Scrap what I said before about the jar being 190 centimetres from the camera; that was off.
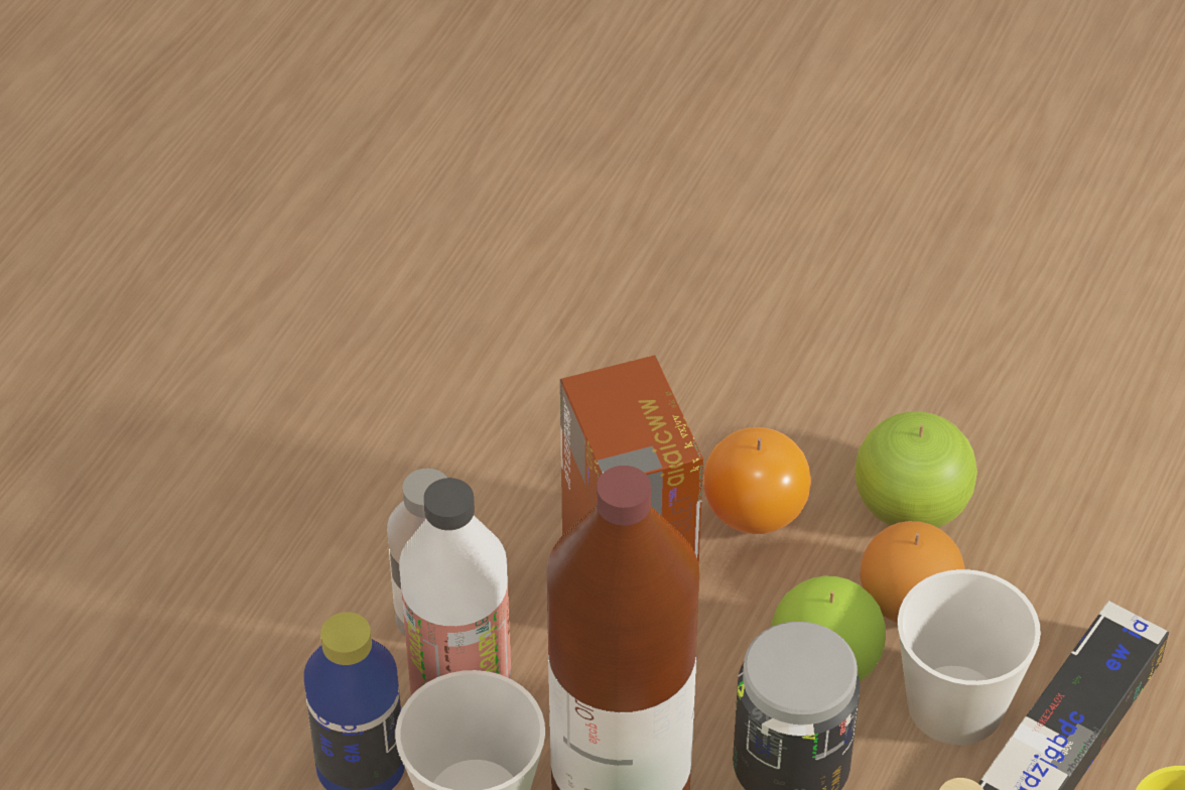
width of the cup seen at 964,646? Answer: Approximately 9 centimetres.
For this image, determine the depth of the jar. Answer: The depth is 170 centimetres.
